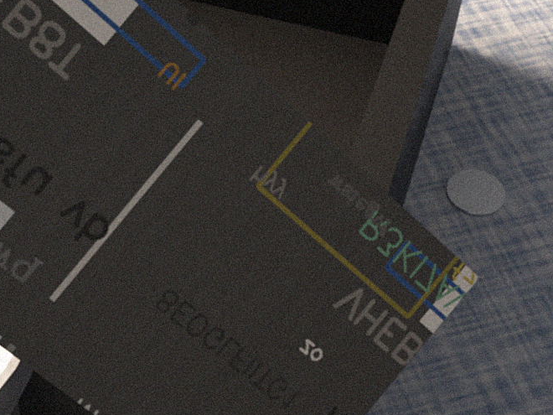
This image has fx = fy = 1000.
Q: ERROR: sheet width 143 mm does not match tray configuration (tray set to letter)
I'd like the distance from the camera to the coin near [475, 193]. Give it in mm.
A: 445 mm
